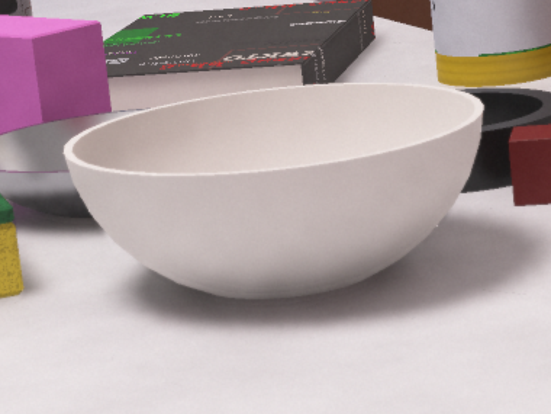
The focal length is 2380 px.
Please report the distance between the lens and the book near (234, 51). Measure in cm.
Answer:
120.5 centimeters.
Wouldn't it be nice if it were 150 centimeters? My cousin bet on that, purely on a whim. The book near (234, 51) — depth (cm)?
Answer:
120.5 centimeters.
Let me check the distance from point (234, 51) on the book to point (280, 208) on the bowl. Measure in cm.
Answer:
43.7 centimeters.
